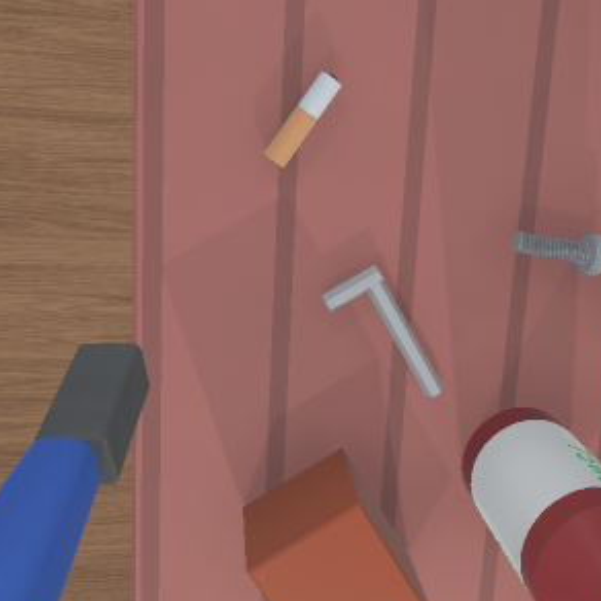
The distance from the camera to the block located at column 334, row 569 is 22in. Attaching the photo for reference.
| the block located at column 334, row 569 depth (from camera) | 22in |
